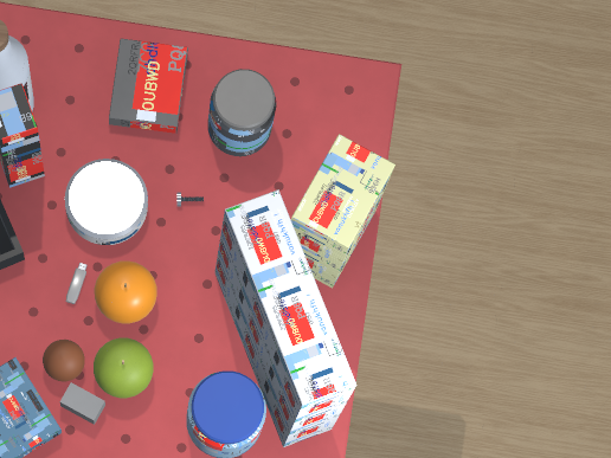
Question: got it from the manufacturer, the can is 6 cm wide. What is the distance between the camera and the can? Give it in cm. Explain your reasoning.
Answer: Actual size = 6.0 cm (your figure)
Endpoints: (65, 201), (147, 201)
Size in pixels = 147 − 65 = 82 px
Focal length ≈ 2330 px
Depth = focal length × actual size ÷ size in pixels = 2330 × 6.0 ÷ 82 = 170.5 cm
